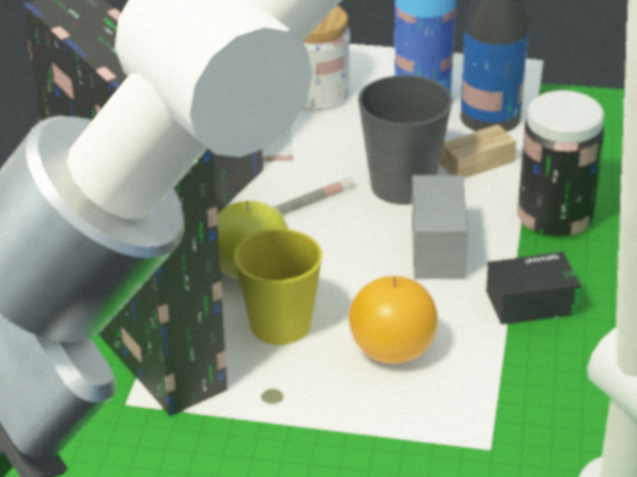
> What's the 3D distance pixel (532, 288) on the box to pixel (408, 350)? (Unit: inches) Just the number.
5.1
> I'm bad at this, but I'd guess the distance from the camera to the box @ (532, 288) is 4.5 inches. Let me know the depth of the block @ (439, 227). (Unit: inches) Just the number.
52.8
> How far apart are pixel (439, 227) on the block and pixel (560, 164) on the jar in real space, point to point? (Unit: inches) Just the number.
4.9
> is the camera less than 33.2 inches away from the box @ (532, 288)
no
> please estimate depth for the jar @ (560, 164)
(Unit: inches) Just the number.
53.8
